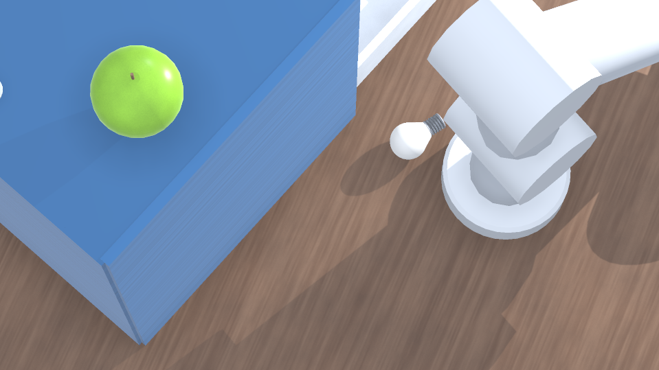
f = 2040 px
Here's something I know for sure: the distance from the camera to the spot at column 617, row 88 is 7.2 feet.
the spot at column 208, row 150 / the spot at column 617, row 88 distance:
1.9 feet
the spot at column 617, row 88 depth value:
7.2 feet
